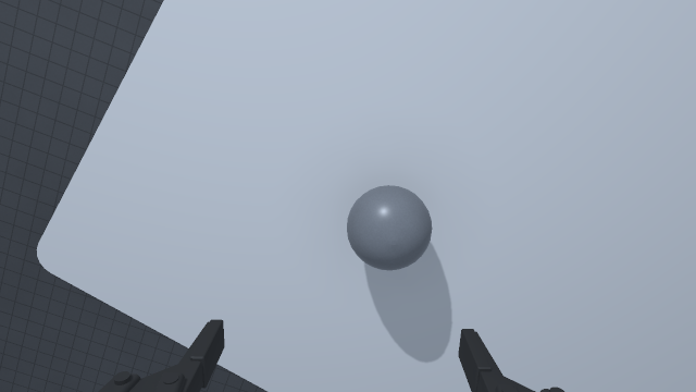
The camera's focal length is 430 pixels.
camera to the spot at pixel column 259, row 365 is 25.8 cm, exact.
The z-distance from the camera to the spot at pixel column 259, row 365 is 25.8 cm.
